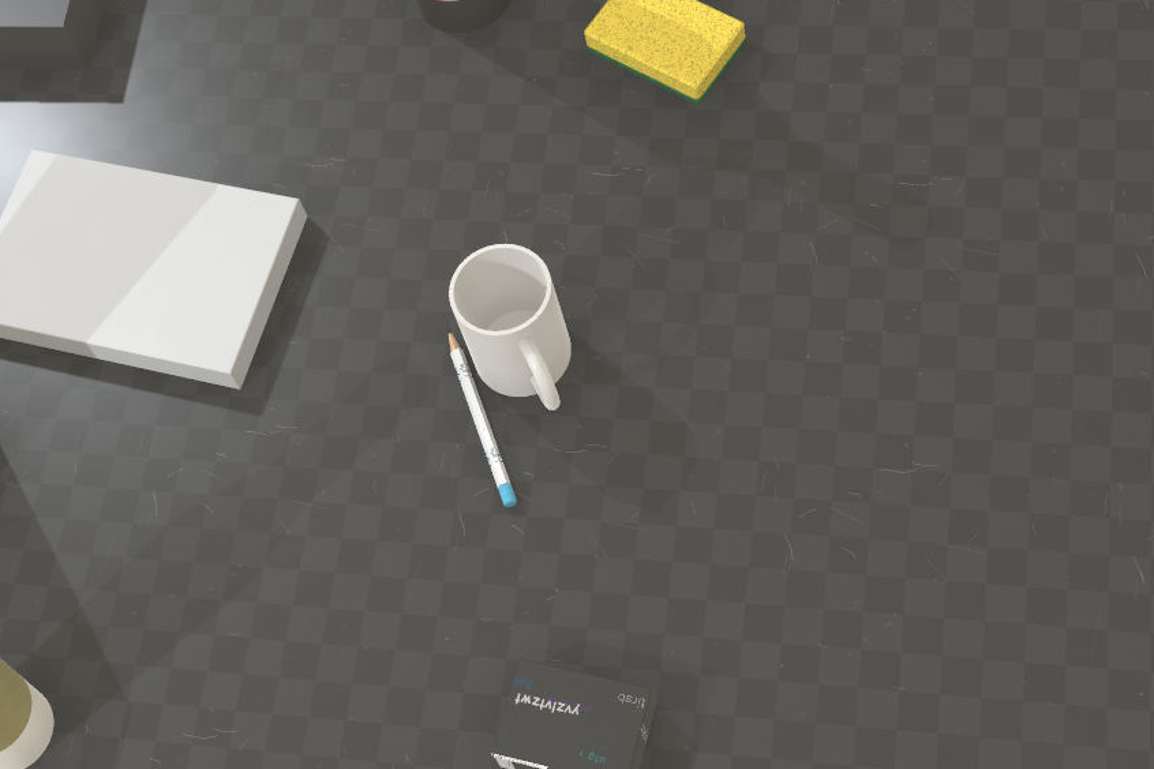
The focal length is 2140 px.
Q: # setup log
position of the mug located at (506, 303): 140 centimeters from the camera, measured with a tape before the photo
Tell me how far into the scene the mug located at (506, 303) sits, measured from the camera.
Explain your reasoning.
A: Distance ~ 140.0 cm (given)
No estimate is needed, so the answer is 140.0 cm.
